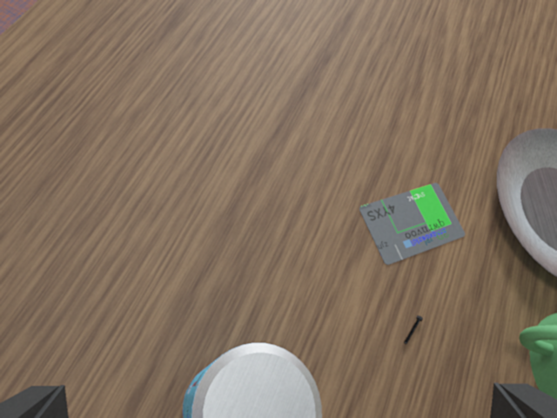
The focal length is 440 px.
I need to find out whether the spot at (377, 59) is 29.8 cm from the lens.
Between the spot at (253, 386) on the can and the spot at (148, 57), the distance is 31 cm.
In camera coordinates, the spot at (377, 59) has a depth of 44.8 cm.
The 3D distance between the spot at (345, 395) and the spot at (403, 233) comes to 14 cm.
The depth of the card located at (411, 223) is 38.1 cm.
